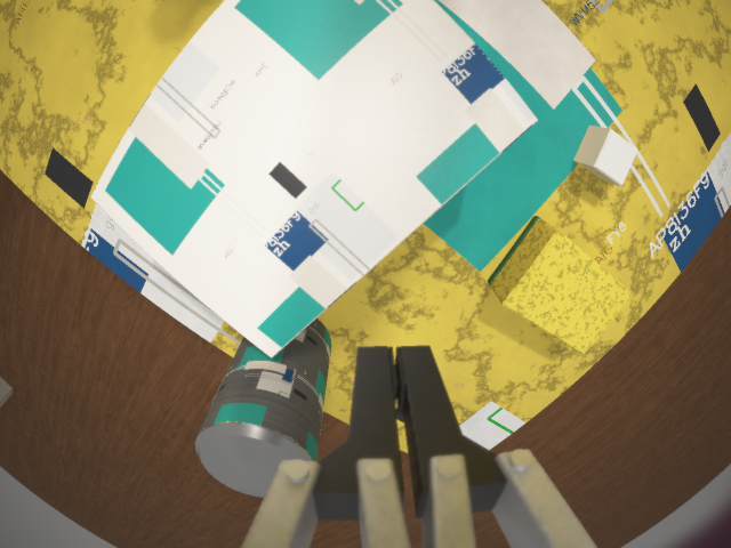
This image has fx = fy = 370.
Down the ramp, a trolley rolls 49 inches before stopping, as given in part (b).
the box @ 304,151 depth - 5.4 inches
